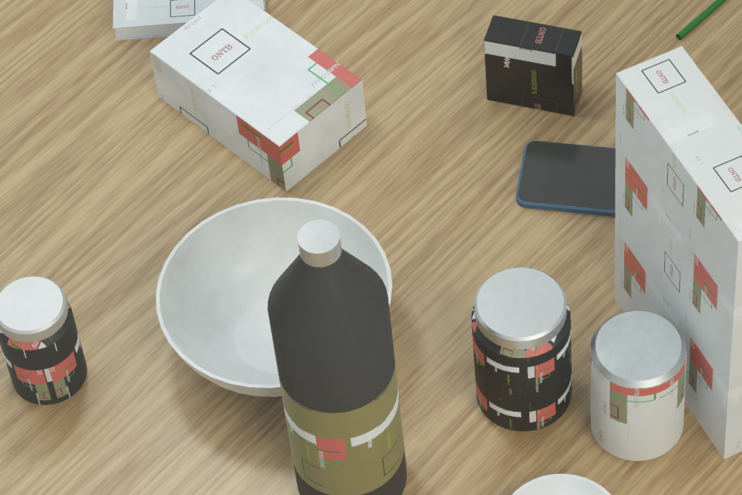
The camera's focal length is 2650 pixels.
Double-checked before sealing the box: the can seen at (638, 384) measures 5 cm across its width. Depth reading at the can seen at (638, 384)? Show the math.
Physical size ≈ 5.0 cm (your figure)
Endpoints: (590, 385), (685, 385)
Size in pixels = 685 - 590 = 95 px
Distance from the camera = focal length · physical size / size in pixels = 2650 · 5.0 / 95 = 139.5 cm
